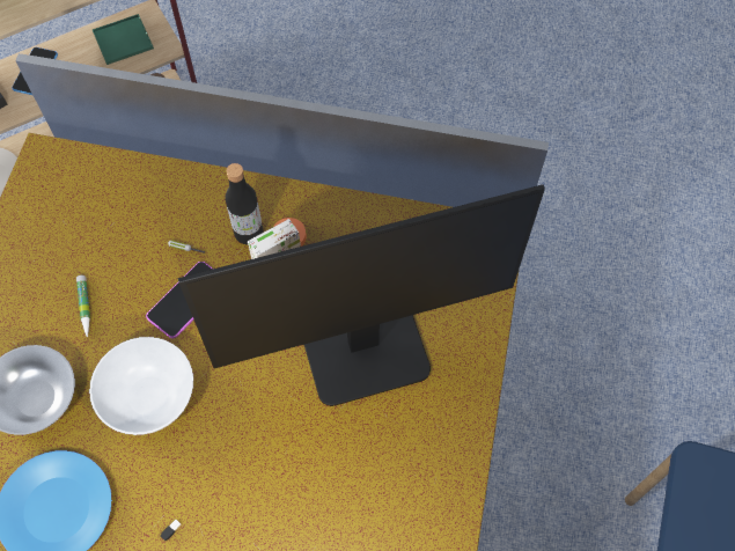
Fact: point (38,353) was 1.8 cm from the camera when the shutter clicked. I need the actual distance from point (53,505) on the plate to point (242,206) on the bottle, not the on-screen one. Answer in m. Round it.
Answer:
0.6 meters
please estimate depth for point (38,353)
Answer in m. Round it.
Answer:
Roughly 1.8 meters. The 1.8 cm figure must have the wrong number or unit.
